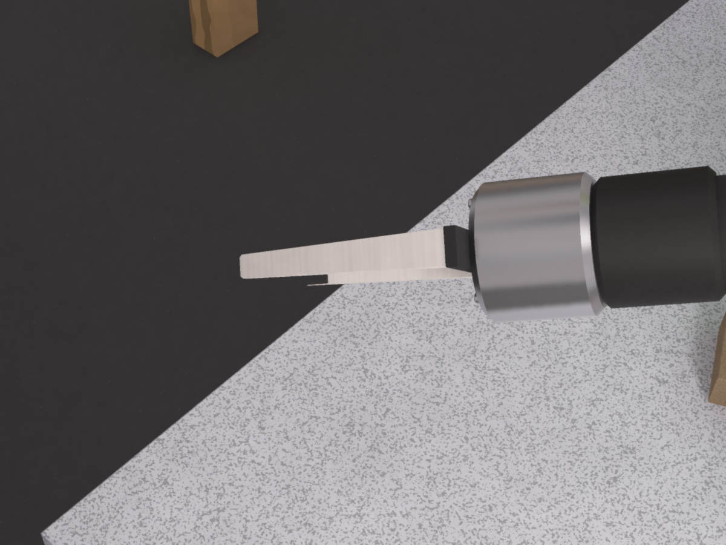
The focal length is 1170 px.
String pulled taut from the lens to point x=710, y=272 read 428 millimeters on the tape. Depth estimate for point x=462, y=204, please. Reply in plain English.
The range from the camera to point x=462, y=204 is 947 millimeters.
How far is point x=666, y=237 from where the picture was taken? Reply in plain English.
The scene depth at point x=666, y=237 is 429 millimeters.
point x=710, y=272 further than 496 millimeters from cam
no
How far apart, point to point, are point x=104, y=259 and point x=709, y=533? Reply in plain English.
Measured point to point, point x=104, y=259 and point x=709, y=533 are 1175 millimeters apart.
